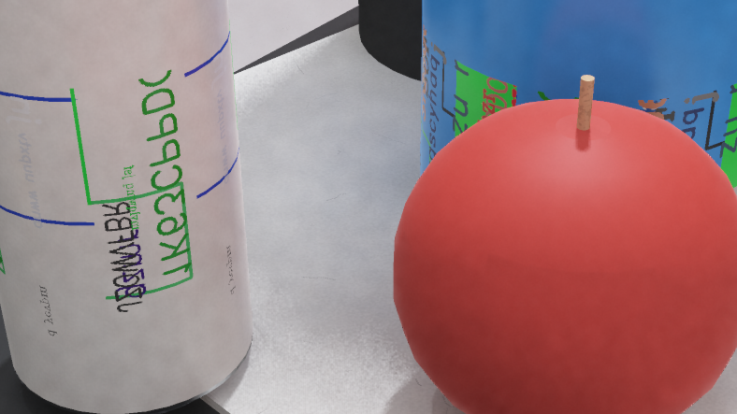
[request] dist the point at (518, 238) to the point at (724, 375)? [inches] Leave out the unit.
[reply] 3
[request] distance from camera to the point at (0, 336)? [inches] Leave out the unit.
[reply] 12
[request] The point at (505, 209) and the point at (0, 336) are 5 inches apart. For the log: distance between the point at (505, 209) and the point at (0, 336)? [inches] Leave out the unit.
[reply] 5
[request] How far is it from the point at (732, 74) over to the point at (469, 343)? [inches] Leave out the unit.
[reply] 4
